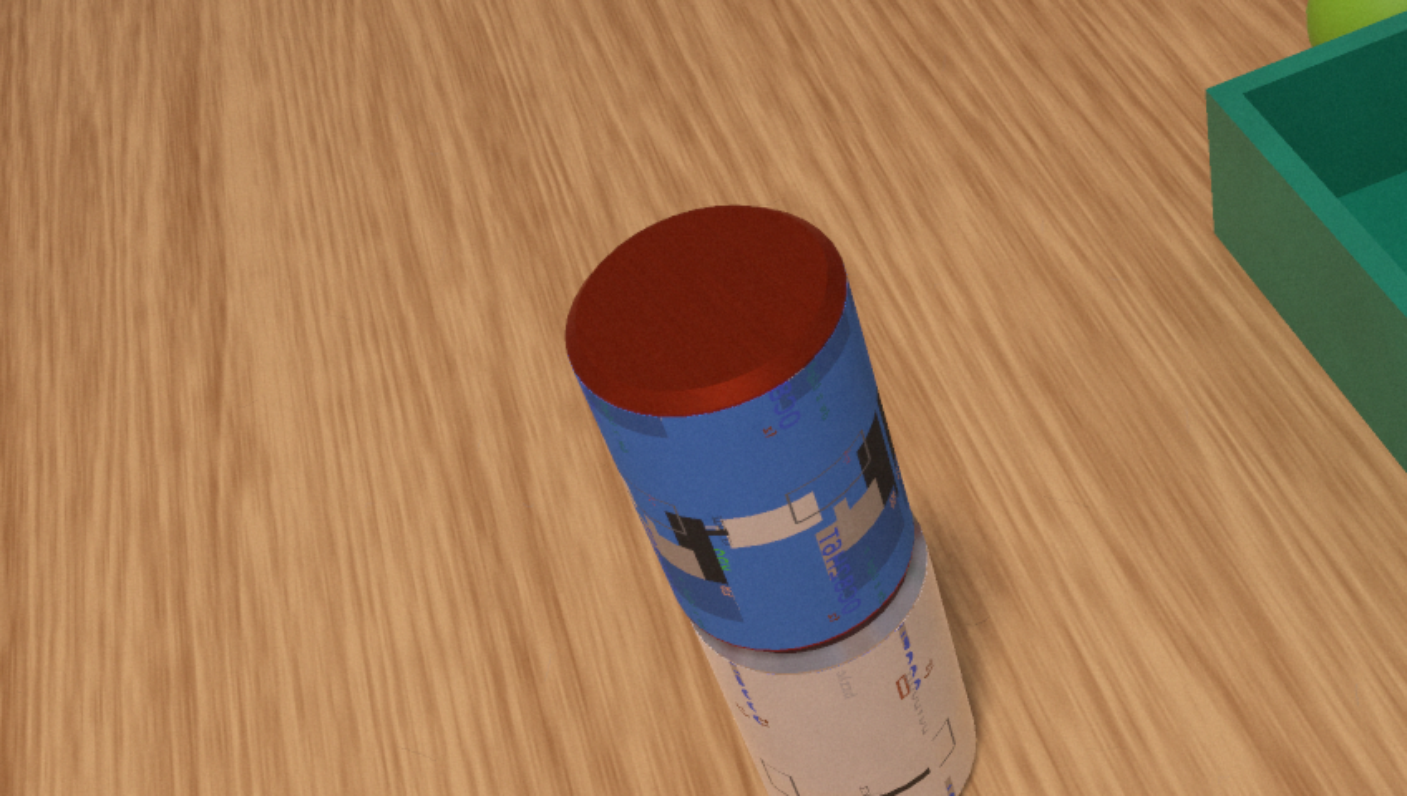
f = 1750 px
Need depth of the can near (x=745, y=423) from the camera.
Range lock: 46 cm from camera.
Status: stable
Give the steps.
Depth ≈ 46.0 cm (as stated)
So the depth is 46.0 cm.
